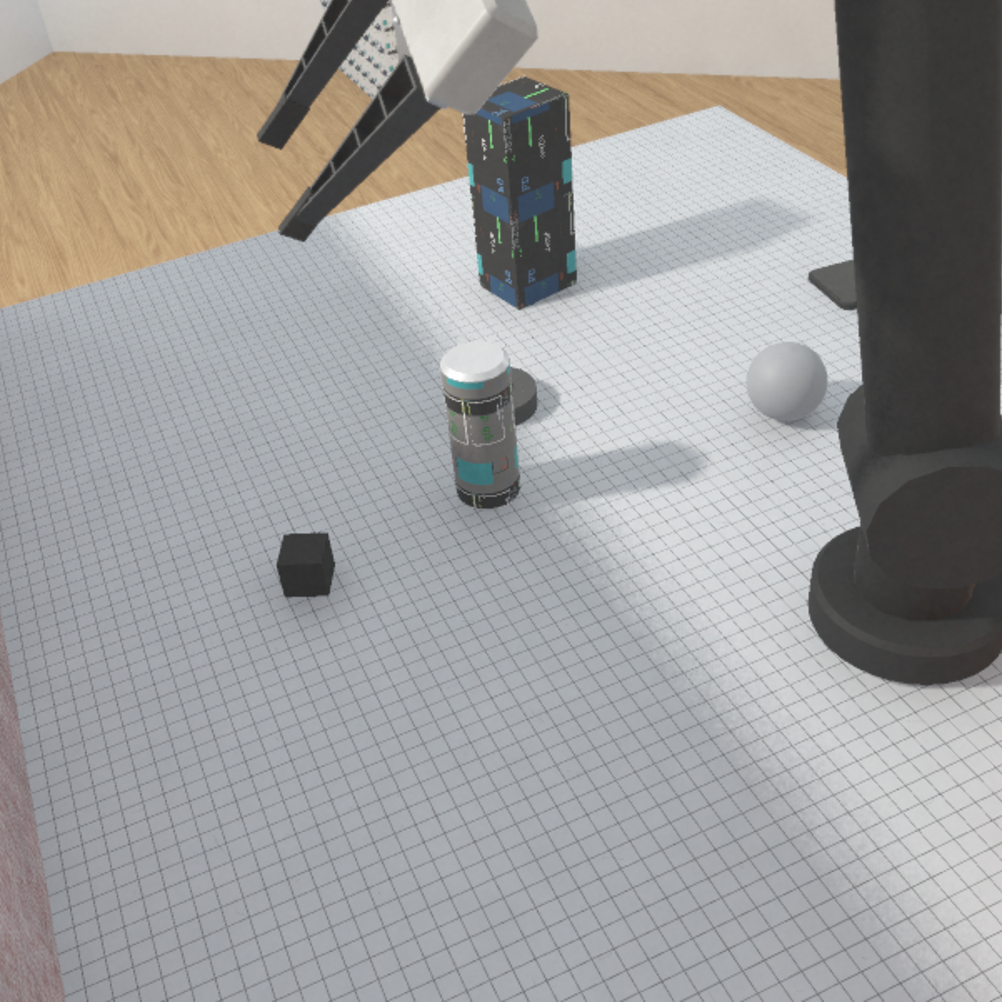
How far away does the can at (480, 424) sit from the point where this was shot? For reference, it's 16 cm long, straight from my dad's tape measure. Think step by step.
True size: about 16.0 cm (as stated)
Opposite edges: (472, 342), (489, 508)
Size in pixels = sqrt((489 - 472)^2 + (508 - 342)^2) = 167 px
Focal length: about 1180 px
Distance = focal length * true size / size in pixels = 1180 * 16.0 / 167 = 113.1 cm
